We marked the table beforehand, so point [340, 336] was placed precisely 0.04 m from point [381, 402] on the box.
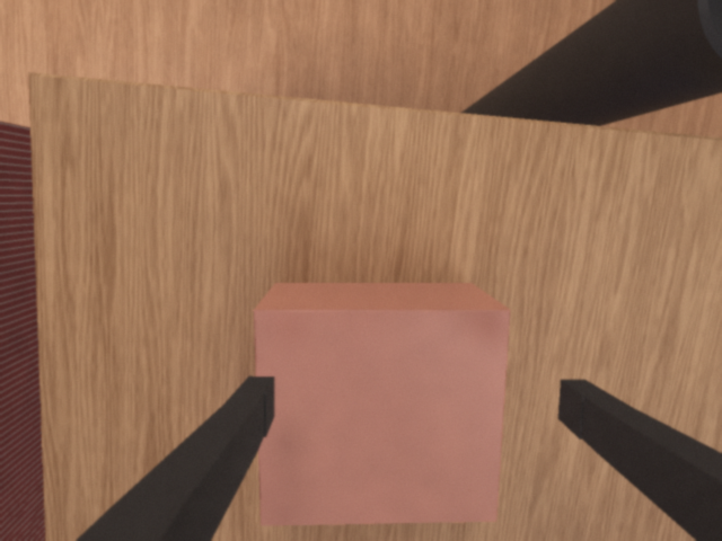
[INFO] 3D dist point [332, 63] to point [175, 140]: 0.938 m
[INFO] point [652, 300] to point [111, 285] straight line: 0.344 m
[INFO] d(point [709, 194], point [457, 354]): 0.202 m
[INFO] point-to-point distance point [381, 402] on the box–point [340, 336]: 0.04 m
